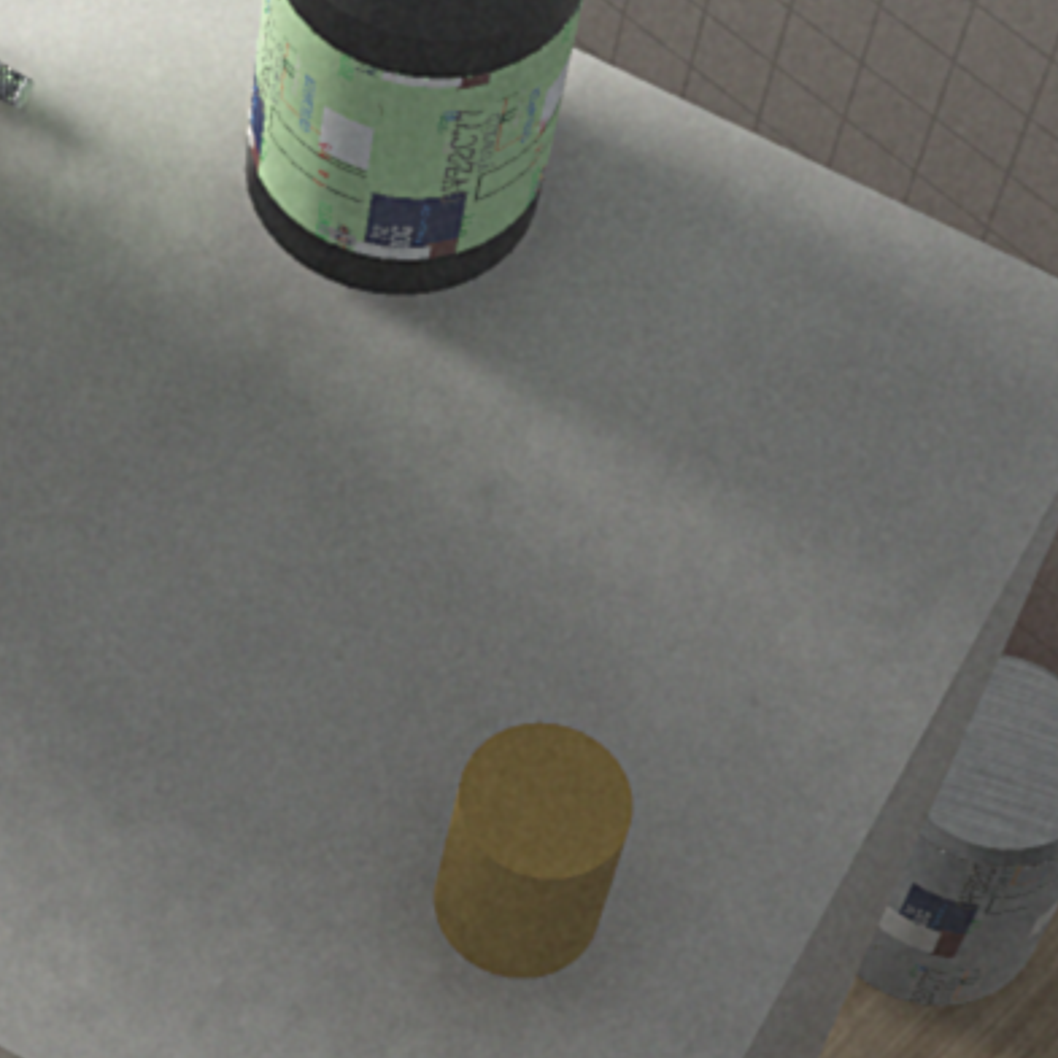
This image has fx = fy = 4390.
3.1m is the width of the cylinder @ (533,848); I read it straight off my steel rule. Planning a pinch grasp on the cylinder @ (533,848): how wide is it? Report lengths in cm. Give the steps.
3.1m can't be right, so I'll go by the picture.
Depth ≈ 87.9 cm
Opposite edges: (450, 830), (612, 871)
Apparent size = sqrt((612 - 450)^2 + (871 - 830)^2) = 167 px
Actual size = depth * apparent size / focal length = 87.9 * 167 / 4390 = 3.3 cm
